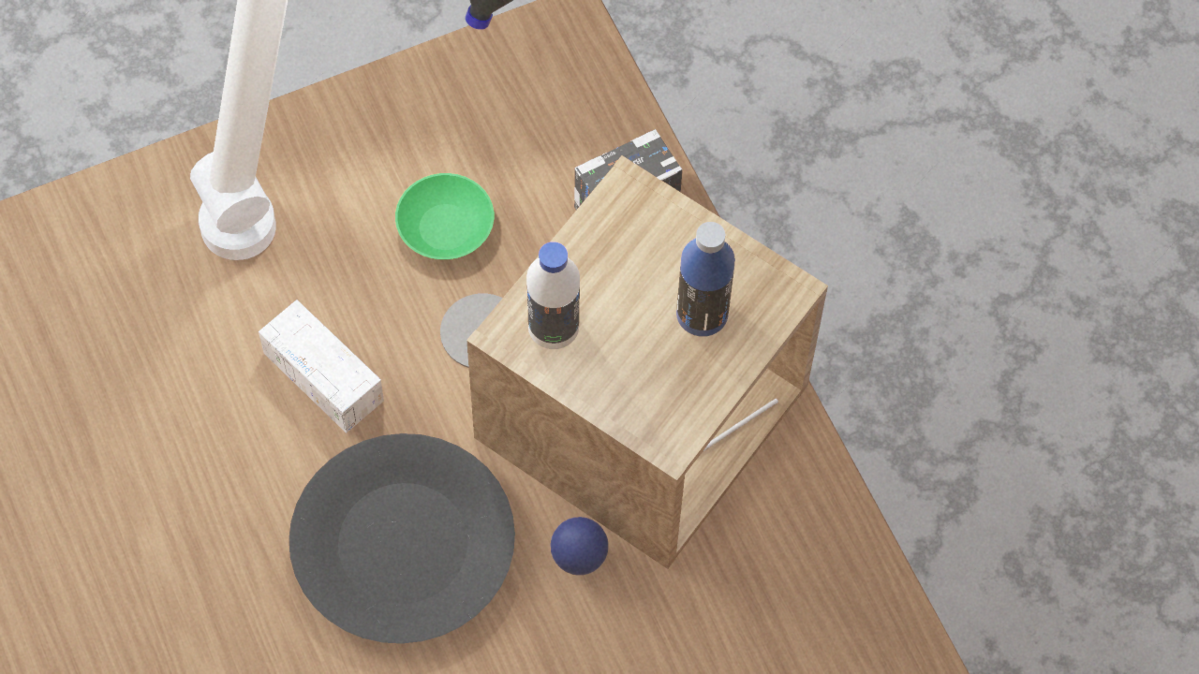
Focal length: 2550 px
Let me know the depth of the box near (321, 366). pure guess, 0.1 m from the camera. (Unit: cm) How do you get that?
True size ≈ 15.9 cm
Edges: (273, 319), (369, 412)
Apparent size = √((369 - 273)² + (412 - 319)²) = 134 px
Distance = focal length · true size / apparent size = 2550 · 15.9 / 134 = 302.6 cm
